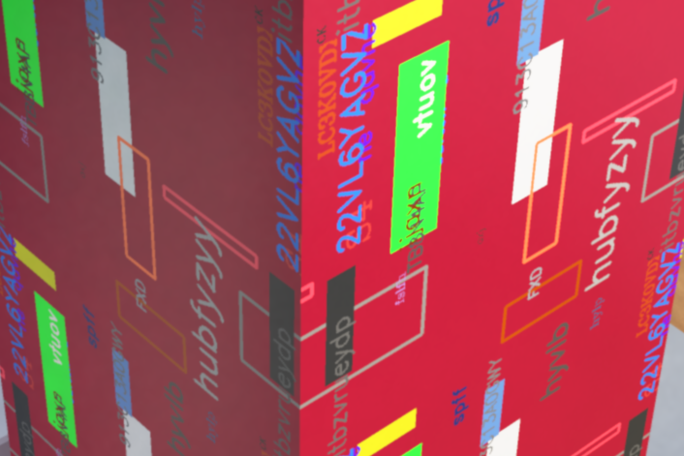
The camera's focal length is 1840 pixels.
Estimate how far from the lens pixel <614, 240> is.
0.245 metres.
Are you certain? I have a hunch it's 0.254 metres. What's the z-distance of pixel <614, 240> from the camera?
0.245 metres.
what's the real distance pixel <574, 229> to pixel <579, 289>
0.012 metres.
